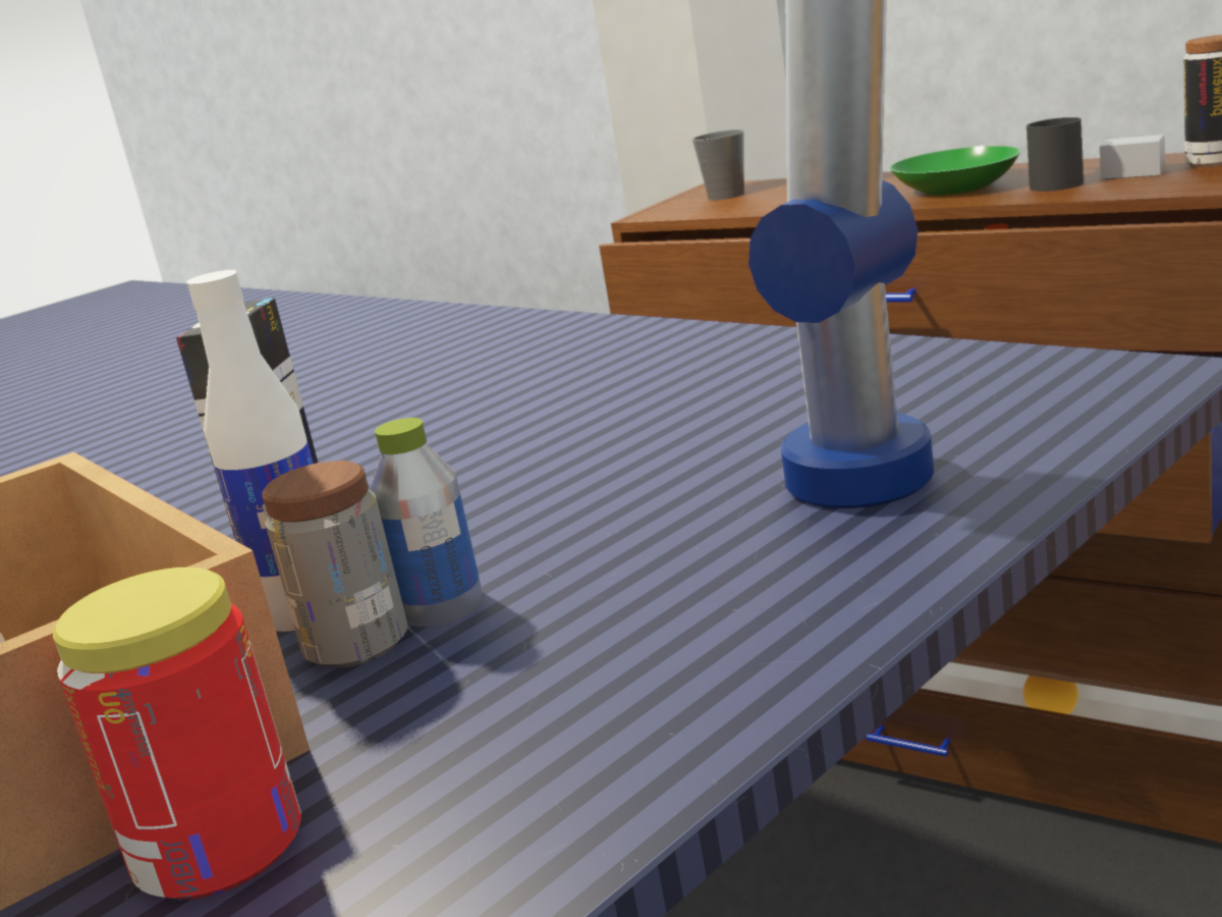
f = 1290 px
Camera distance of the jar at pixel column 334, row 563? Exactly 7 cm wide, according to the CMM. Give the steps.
Actual size ≈ 7.0 cm (given)
Endpoints: (280, 578), (388, 551)
Size in pixels = √((388 − 280)² + (578 − 551)²) = 111 px
Distance = focal length × actual size ÷ size in pixels = 1290 × 7.0 ÷ 111 = 81.4 cm
